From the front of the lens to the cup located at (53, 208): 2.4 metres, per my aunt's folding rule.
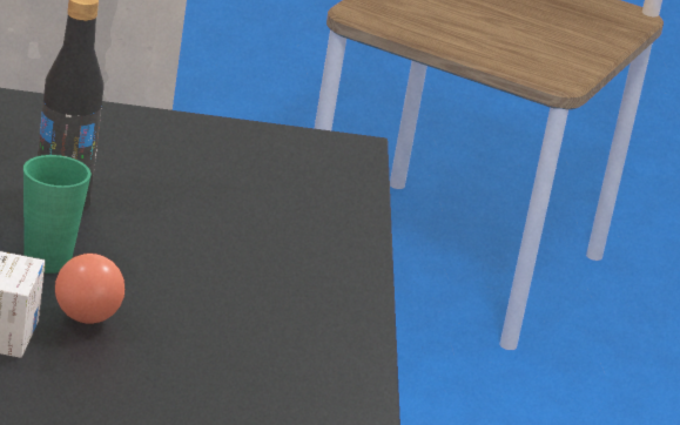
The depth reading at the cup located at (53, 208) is 2.4 metres.
